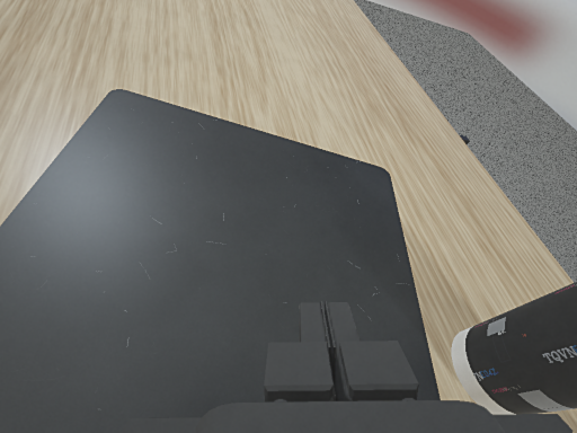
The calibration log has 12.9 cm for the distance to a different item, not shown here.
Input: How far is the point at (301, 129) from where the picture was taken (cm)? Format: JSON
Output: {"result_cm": 36.1}
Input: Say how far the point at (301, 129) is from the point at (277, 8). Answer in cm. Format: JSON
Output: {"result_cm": 34.9}
